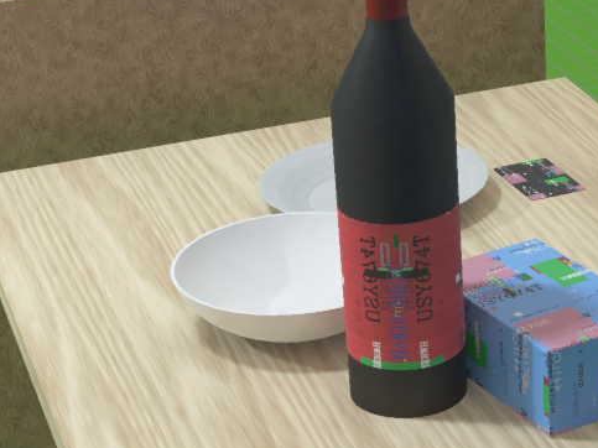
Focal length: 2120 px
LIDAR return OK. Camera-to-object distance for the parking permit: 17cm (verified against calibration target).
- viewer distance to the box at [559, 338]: 150cm
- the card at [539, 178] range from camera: 194cm
